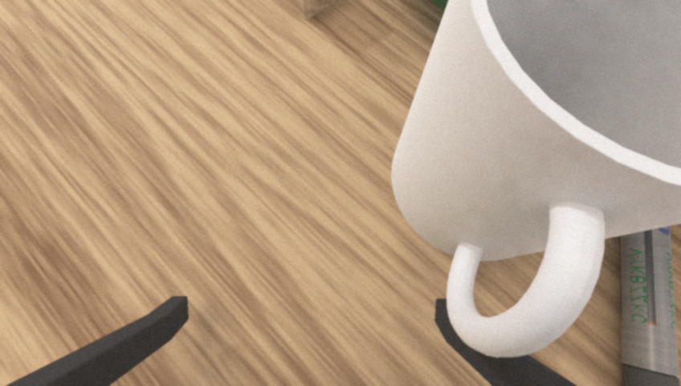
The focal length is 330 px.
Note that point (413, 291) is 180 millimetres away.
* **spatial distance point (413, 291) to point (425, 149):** 91 millimetres
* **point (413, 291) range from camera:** 180 millimetres
